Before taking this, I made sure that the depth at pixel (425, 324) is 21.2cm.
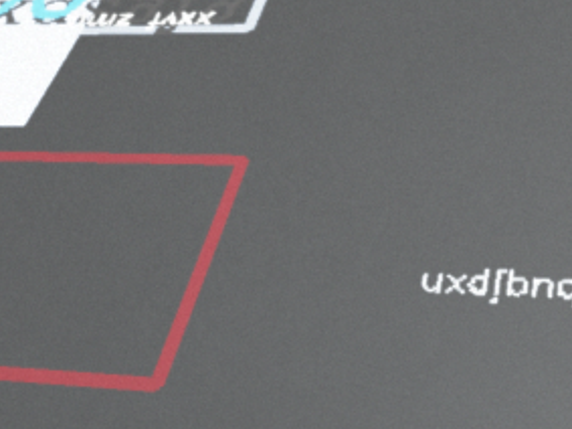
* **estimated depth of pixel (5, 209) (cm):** 26.8
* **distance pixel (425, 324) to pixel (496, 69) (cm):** 8.1
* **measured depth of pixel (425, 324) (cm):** 21.2
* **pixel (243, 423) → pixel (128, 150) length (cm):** 9.4
